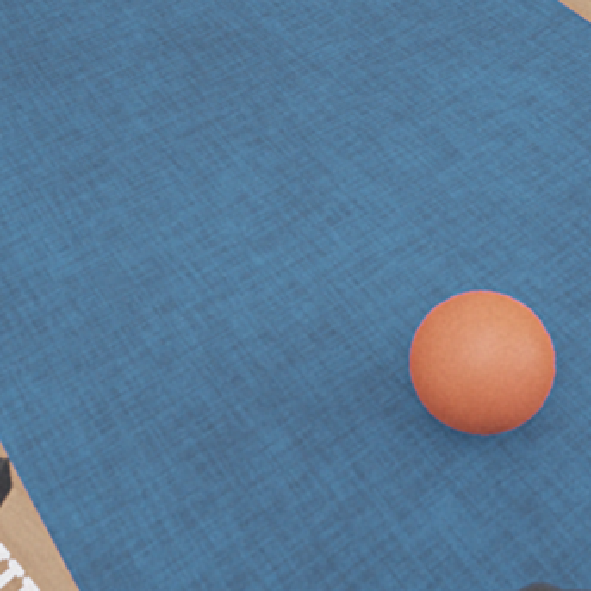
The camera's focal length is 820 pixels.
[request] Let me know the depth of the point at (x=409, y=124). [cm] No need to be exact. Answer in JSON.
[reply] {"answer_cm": 34}
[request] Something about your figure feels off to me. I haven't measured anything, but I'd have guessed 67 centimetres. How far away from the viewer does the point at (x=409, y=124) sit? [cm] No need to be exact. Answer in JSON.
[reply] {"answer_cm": 34}
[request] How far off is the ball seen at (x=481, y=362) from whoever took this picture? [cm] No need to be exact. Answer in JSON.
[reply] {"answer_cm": 23}
